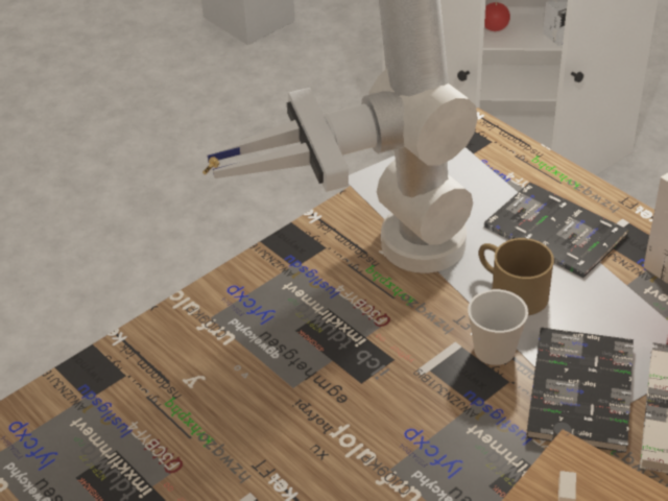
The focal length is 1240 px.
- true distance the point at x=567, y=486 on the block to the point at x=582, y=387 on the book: 0.36 metres
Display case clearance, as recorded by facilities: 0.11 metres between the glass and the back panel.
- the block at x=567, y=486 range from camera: 1.33 metres
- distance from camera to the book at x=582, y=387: 1.67 metres
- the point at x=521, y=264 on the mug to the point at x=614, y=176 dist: 1.59 metres
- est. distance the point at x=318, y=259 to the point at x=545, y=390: 0.42 metres
